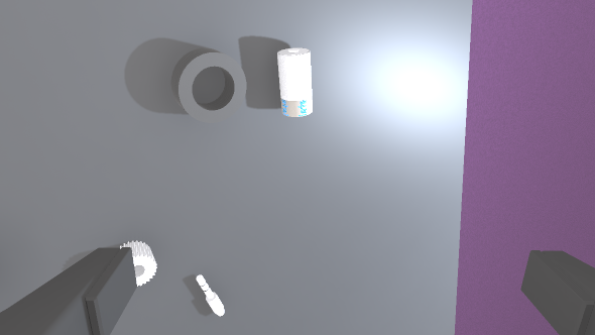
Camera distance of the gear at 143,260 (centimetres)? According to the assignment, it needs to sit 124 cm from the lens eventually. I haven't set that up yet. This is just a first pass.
Roughly 31 cm
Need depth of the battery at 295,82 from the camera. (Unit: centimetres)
Roughly 31 cm
